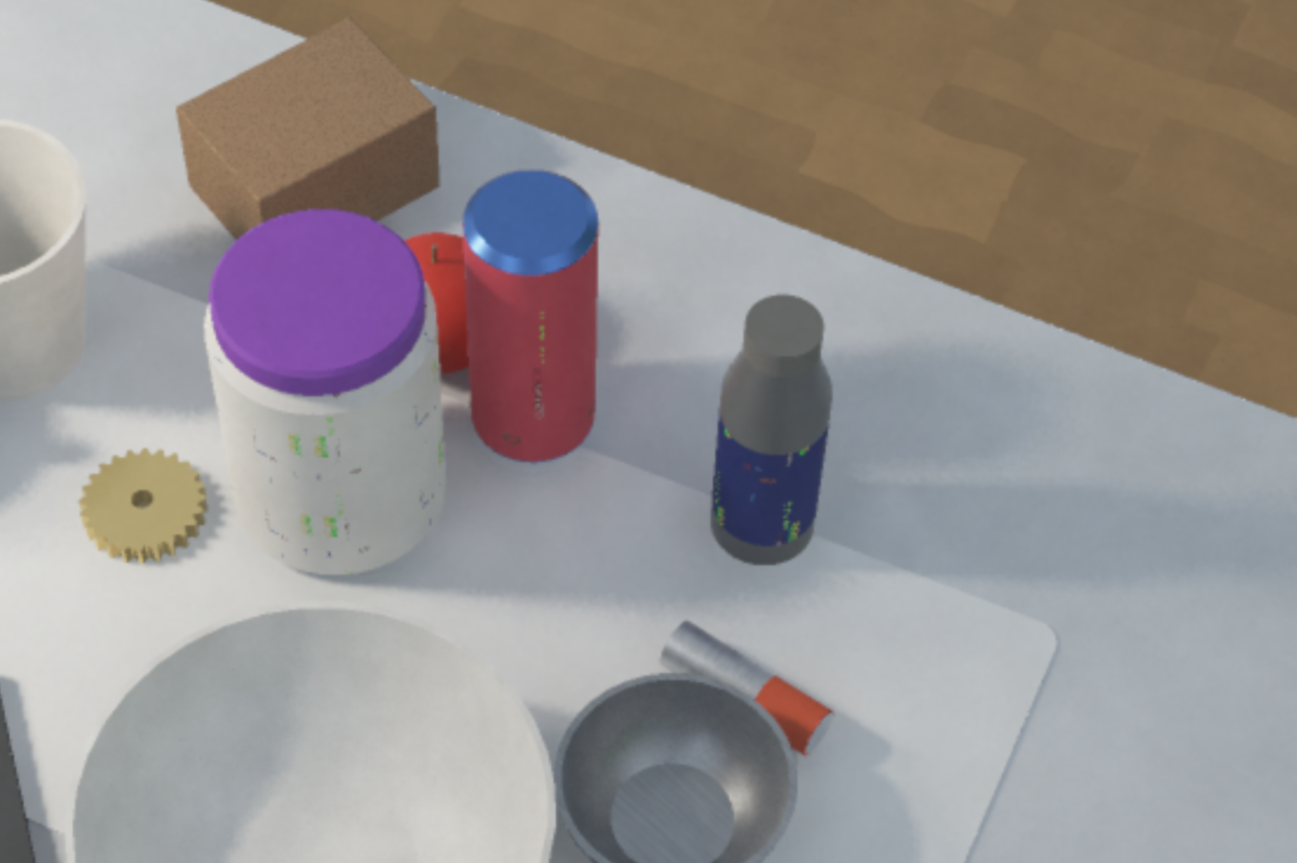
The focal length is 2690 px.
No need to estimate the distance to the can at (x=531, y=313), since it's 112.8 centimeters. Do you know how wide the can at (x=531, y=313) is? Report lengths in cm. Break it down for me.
Distance from the camera: about 112.8 cm (given)
Edge pixels: (467, 315), (596, 315)
Span in pixels = 596 - 467 = 129 px
Actual span = distance from the camera * span in pixels / focal length = 112.8 * 129 / 2690 = 5.4 cm
